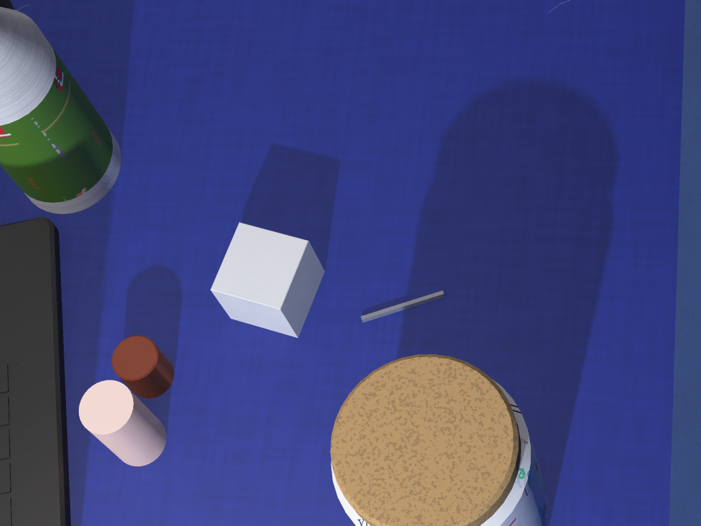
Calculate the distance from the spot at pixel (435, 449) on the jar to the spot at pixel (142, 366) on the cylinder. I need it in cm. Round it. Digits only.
21
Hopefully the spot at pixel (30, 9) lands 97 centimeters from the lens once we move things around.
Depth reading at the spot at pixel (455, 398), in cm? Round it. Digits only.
67
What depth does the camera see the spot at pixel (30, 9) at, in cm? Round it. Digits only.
96
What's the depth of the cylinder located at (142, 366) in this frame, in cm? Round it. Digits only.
81
